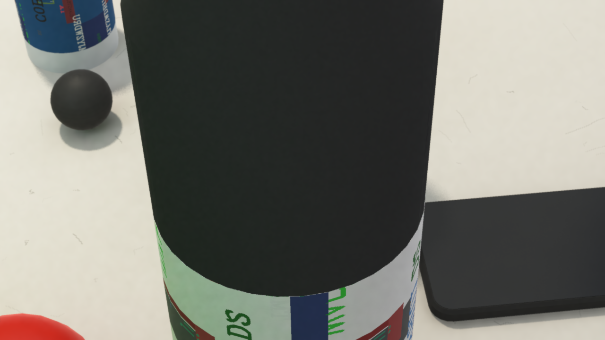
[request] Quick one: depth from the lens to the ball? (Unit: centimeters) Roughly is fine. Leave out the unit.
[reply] 58
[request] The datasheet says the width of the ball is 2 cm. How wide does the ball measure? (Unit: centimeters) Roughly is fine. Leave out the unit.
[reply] 2
